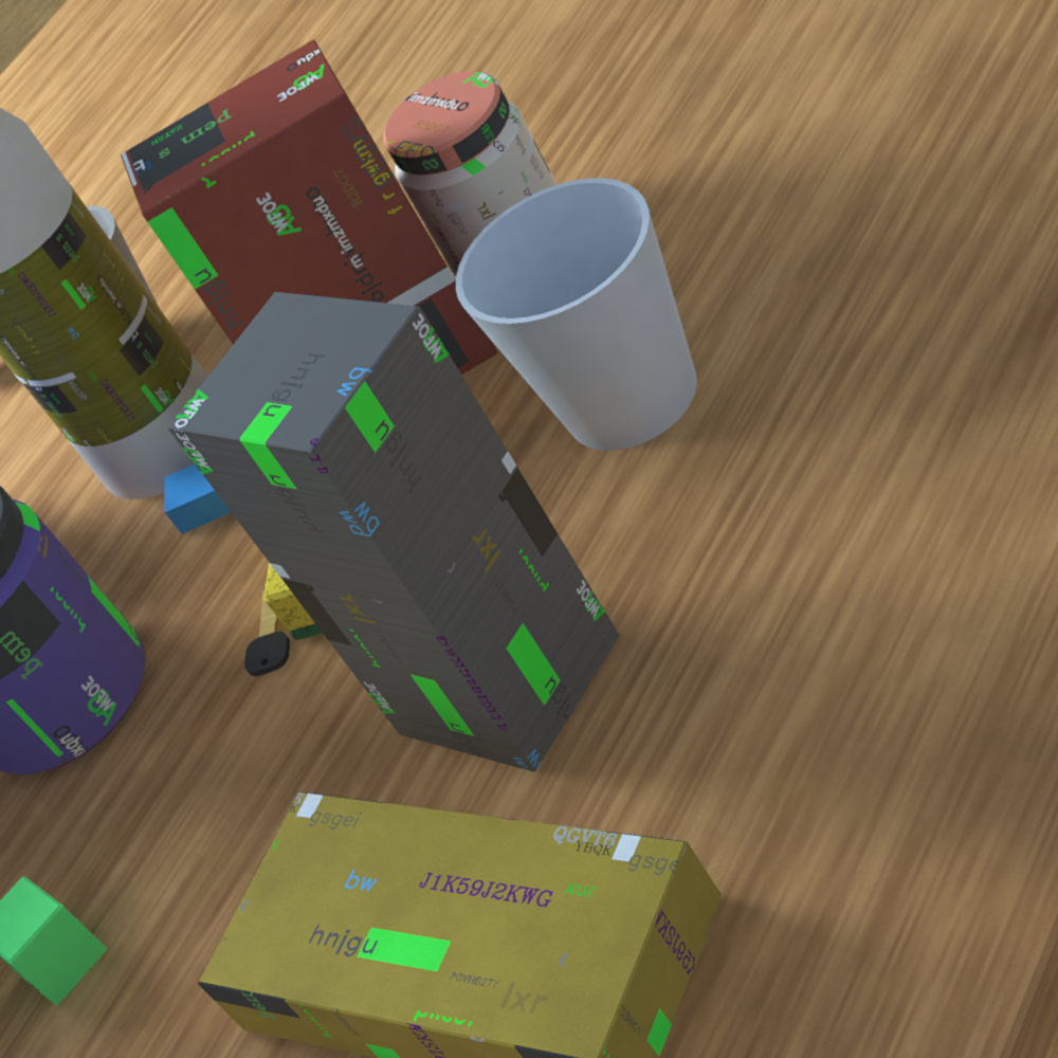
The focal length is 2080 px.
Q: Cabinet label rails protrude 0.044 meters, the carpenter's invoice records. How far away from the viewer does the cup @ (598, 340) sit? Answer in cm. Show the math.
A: Physical size: about 11.7 cm
Edges: (536, 194), (610, 450)
Size in the image = sqrt((610 - 536)^2 + (450 - 194)^2) = 266 px
Depth = focal length * physical size / size in the image = 2080 * 11.7 / 266 = 91.5 cm
